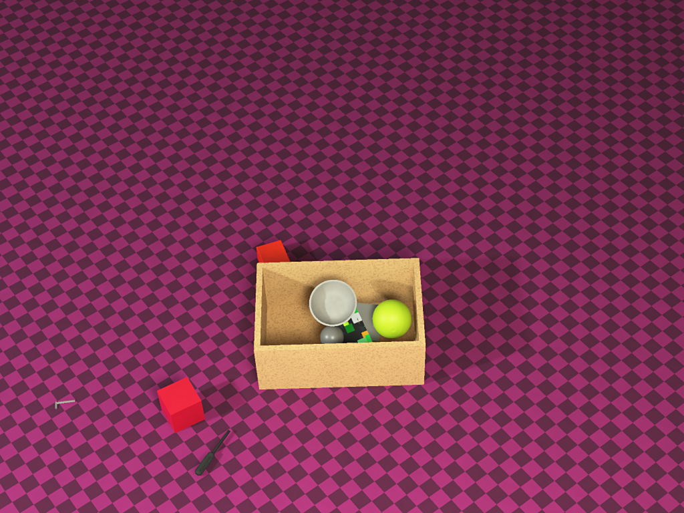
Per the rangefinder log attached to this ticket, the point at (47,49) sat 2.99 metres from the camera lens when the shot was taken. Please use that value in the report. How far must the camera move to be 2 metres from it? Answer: 0.99 metres
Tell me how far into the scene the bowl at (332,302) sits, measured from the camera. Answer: 2.35 metres
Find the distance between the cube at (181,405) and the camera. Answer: 2.25 metres
